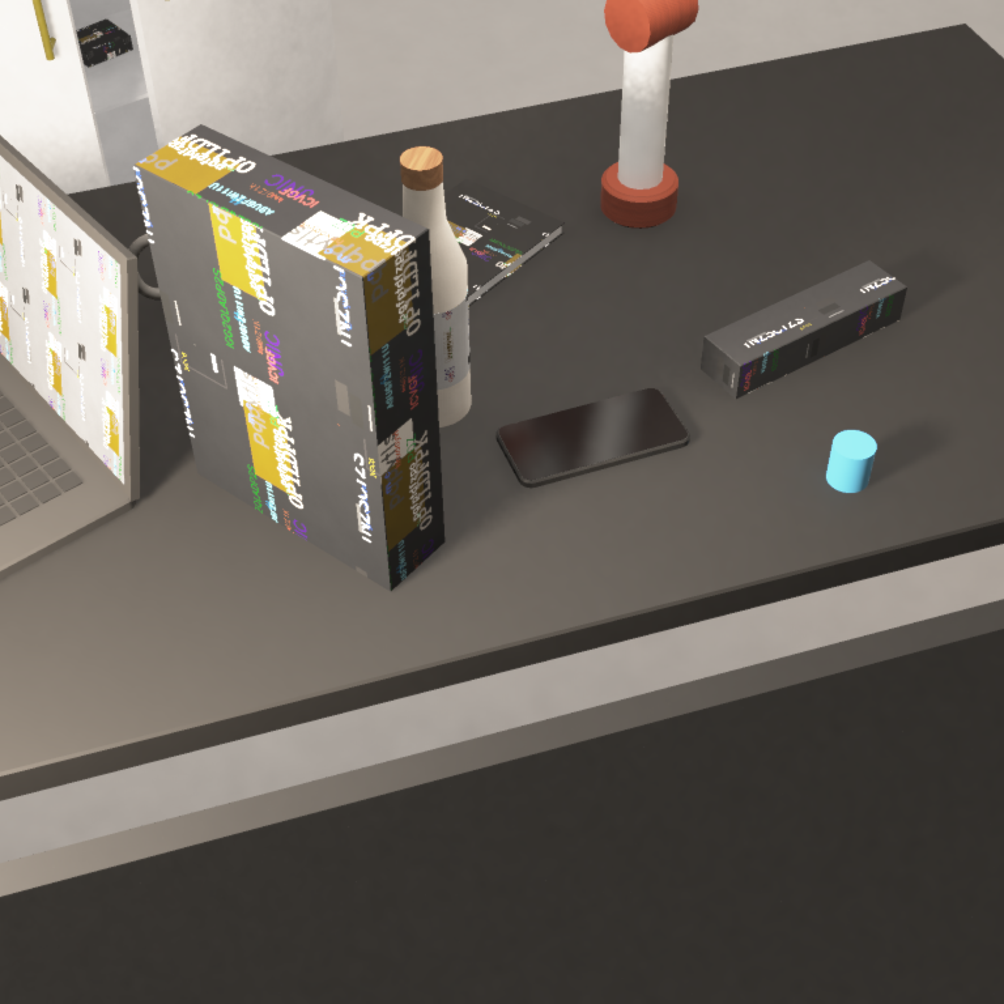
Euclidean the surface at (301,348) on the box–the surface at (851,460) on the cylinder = 0.424 metres.
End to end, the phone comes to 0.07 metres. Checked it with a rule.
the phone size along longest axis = 0.07 metres.
